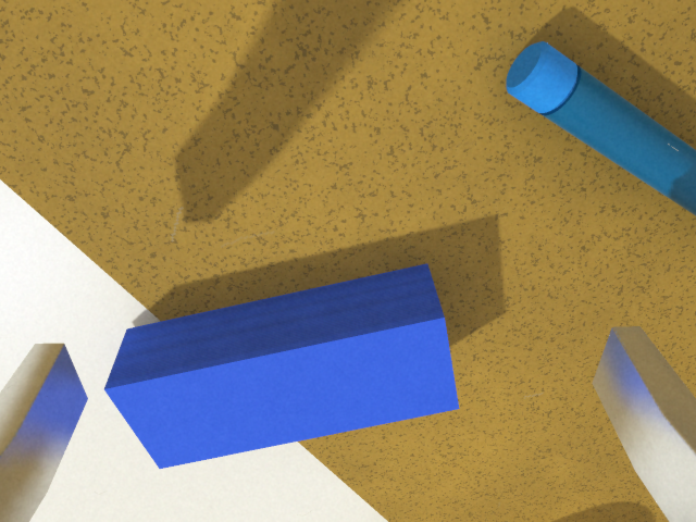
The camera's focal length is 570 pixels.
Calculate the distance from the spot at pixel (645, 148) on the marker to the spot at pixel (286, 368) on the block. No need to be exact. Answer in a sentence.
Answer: The vector from the spot at pixel (645, 148) on the marker to the spot at pixel (286, 368) on the block has a length of 4 inches.
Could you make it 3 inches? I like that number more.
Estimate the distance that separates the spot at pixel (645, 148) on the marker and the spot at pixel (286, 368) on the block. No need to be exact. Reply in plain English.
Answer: Straight-line distance, the spot at pixel (645, 148) on the marker to the spot at pixel (286, 368) on the block: 4 inches.
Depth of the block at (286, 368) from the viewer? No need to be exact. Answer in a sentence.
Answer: Relative to the camera, the block at (286, 368) sits at a depth of 5 inches.
